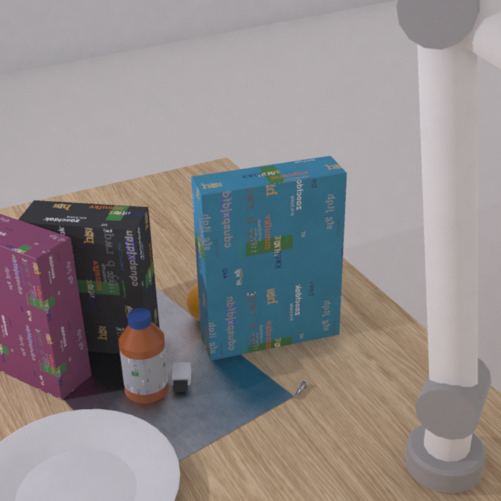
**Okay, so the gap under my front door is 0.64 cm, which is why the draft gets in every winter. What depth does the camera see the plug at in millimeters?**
1123

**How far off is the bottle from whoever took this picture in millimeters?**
1060

